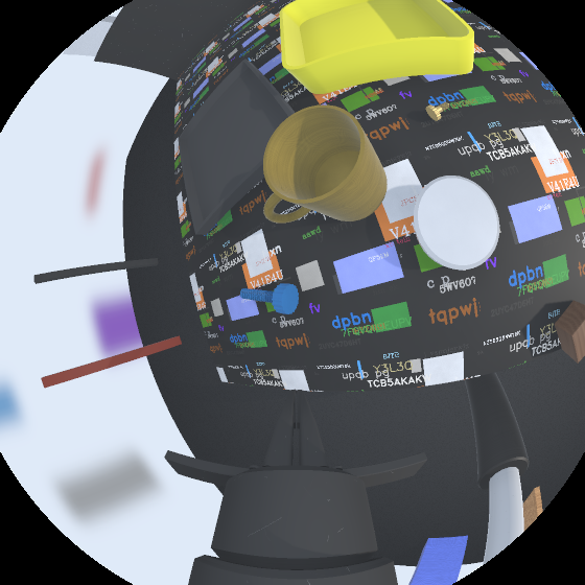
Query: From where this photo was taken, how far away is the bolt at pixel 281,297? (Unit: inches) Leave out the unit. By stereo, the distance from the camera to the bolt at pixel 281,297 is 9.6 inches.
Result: 9.6
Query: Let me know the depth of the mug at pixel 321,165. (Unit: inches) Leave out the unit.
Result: 8.6
